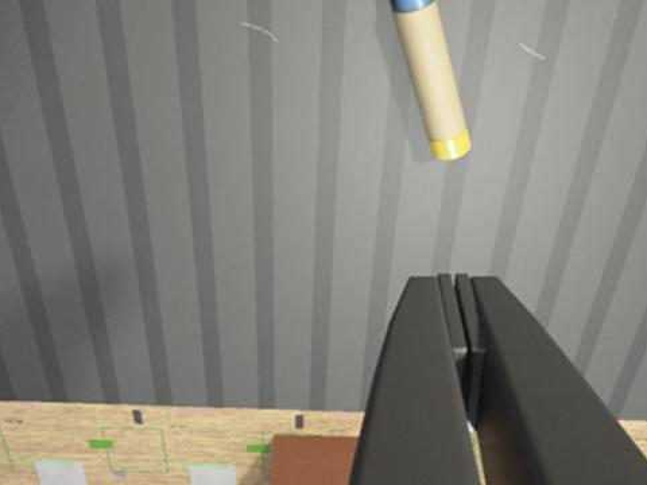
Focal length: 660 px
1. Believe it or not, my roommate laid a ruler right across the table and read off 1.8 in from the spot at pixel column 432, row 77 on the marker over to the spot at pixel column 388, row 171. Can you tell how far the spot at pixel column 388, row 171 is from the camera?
About 9.8 in.
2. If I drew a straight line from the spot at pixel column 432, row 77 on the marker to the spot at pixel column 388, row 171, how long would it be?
1.8 in.
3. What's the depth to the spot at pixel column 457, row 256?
About 10.6 in.
